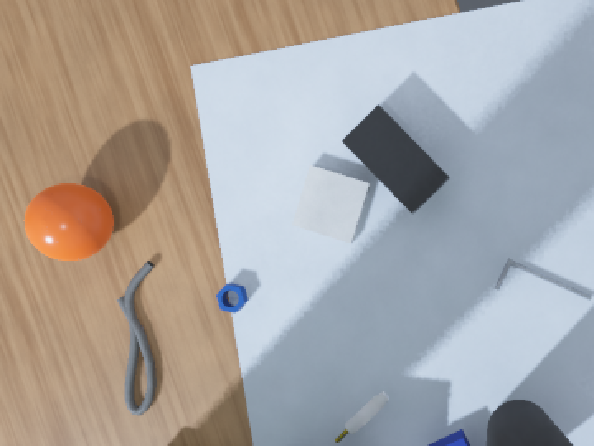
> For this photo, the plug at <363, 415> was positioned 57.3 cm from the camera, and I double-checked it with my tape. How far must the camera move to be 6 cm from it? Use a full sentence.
Going by the figure you gave, it's 51.3 cm.
